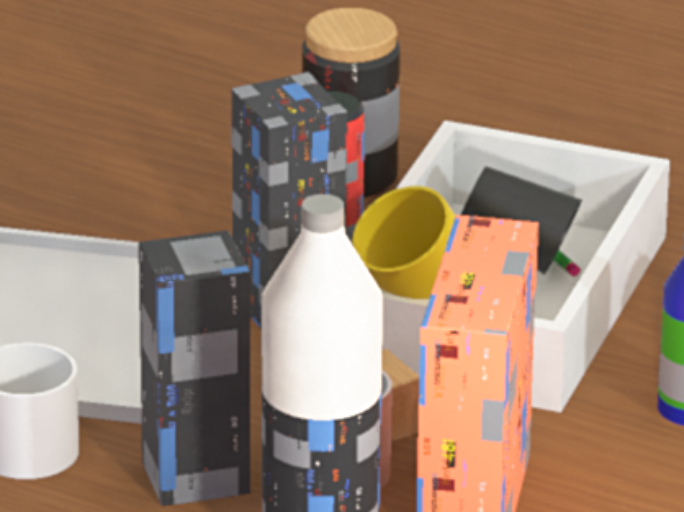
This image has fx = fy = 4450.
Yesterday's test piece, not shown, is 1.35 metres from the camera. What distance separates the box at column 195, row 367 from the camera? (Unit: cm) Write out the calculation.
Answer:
Real size ~ 8.7 cm
Endpoints: (141, 368), (249, 368)
Apparent size = 249 - 141 = 108 px
Depth = focal length * real size / apparent size = 4450 * 8.7 / 108 = 358.5 cm
